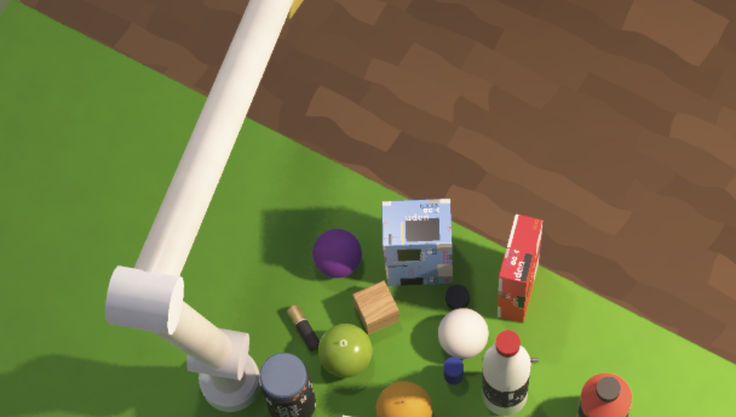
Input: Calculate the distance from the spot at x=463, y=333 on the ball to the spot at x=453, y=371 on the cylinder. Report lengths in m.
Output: 0.05 m.
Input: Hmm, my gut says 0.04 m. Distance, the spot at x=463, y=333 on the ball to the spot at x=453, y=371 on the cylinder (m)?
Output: 0.05 m.
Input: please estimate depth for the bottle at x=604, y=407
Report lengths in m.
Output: 2.4 m.
